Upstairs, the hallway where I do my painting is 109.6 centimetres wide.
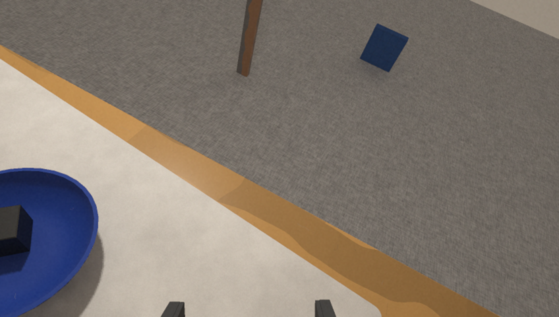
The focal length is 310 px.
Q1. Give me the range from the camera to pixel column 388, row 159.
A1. around 174 centimetres

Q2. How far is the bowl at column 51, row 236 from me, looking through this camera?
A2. around 25.1 centimetres

